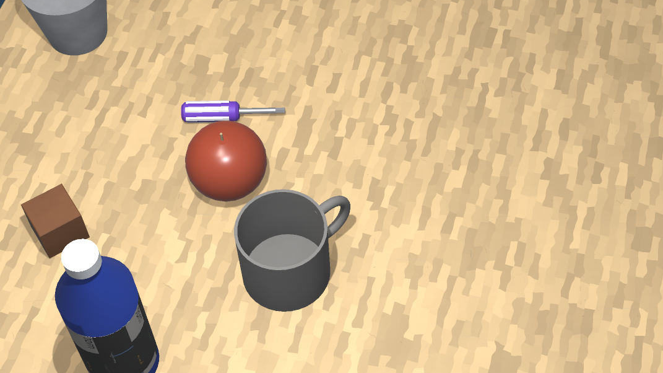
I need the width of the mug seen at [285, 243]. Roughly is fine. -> The mug seen at [285, 243] measures 4 inches across.
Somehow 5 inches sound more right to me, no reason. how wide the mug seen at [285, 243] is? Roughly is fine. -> For the mug seen at [285, 243], the width is 4 inches.
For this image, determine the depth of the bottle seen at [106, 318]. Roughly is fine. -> The bottle seen at [106, 318] is at a depth of 39 inches.
